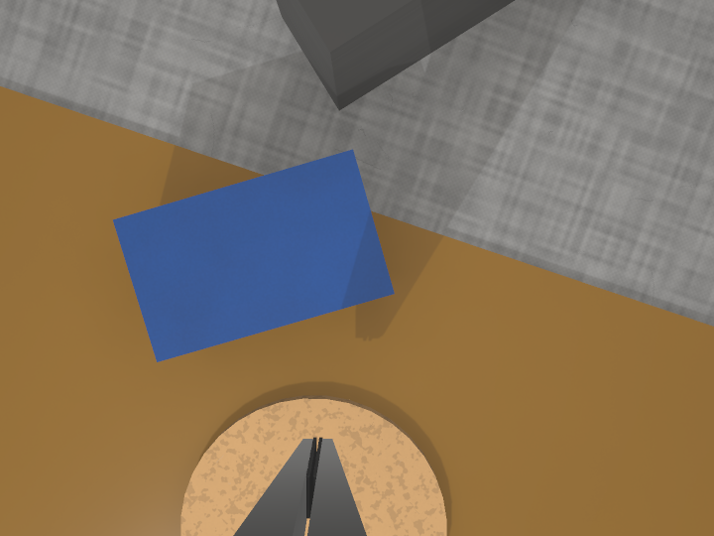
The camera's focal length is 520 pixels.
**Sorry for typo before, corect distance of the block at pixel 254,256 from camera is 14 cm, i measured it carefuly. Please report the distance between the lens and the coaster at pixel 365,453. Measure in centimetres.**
16.8 cm

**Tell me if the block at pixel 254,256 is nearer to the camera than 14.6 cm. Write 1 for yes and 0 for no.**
1

